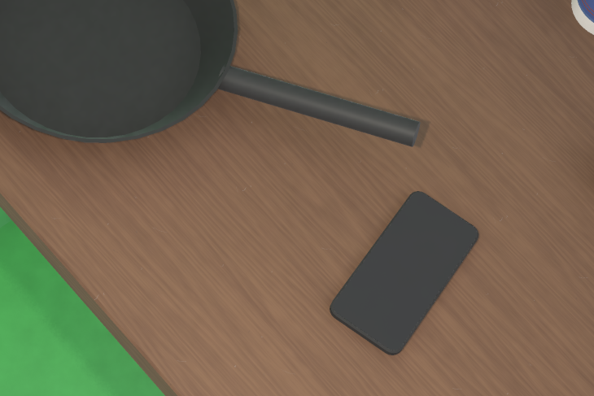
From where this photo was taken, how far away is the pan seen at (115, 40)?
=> 1.285m
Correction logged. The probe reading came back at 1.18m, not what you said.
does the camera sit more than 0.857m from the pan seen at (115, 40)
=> yep
